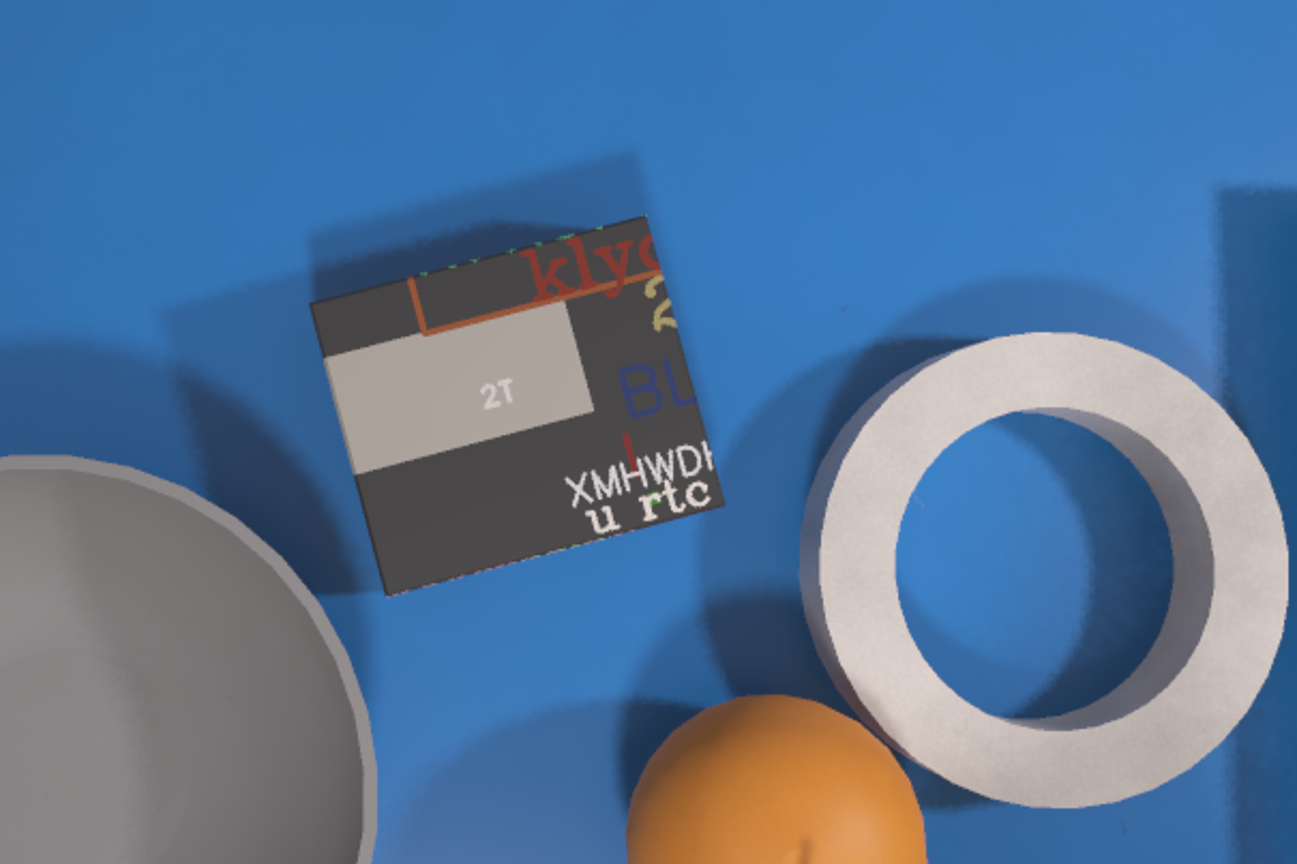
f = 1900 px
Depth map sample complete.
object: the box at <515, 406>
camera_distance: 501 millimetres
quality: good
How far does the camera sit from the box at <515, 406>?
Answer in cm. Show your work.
Depth = 50.1 cm (as stated)
There's nothing to calculate: the depth is 50.1 cm.
